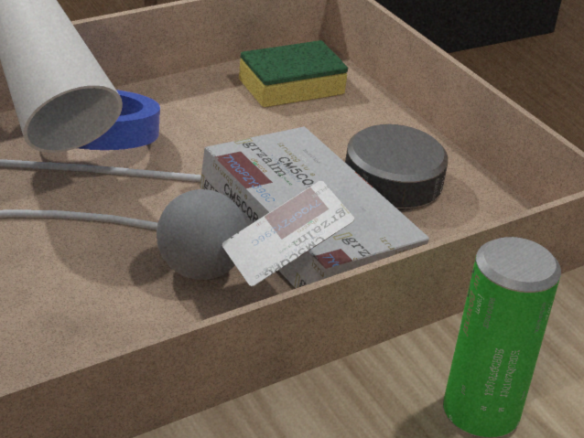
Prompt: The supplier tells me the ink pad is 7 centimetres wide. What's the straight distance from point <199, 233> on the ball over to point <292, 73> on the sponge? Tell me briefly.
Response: Around 29.3 centimetres, point to point.

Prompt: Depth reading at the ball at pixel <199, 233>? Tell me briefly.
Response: I'd say 89.3 centimetres.

